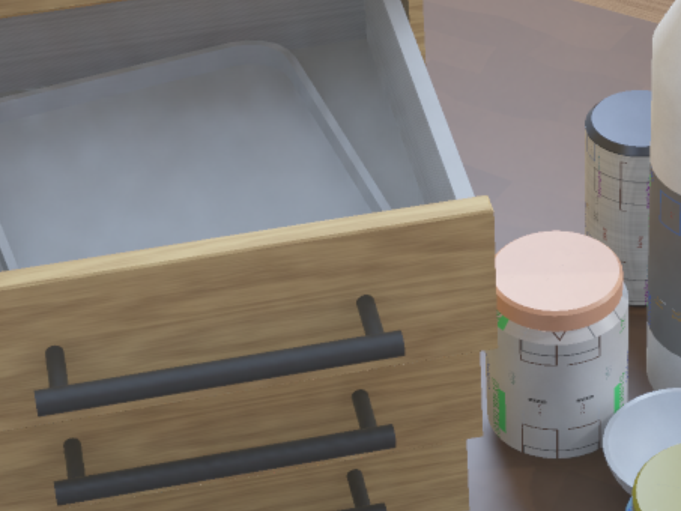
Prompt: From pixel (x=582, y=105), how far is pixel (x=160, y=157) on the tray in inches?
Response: 21.7

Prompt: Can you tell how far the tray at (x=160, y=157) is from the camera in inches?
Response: 46.6

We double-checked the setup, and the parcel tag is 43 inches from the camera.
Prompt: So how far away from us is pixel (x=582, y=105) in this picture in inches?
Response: 65.8

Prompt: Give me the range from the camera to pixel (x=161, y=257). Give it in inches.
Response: 39.6

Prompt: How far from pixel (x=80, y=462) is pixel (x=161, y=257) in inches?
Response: 5.2

